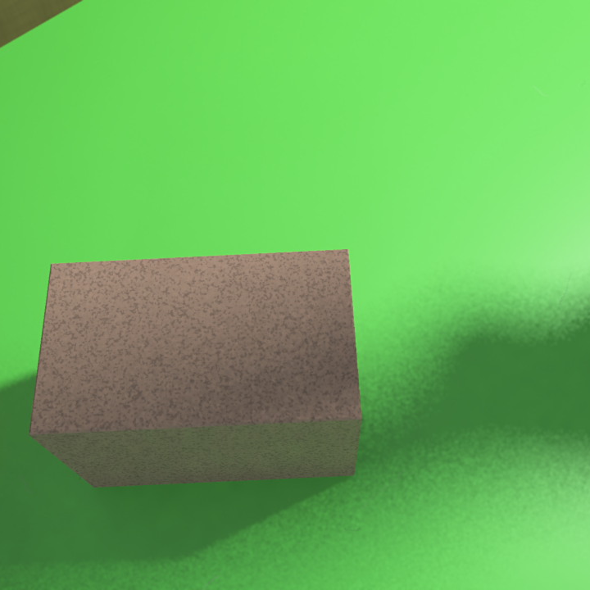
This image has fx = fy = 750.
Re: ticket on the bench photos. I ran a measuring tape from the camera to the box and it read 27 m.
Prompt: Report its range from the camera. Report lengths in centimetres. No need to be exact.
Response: It looks closer to 27 cm, so I'd double-check that 27 m.

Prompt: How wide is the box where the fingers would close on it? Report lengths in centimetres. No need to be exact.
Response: Maybe 12 cm.

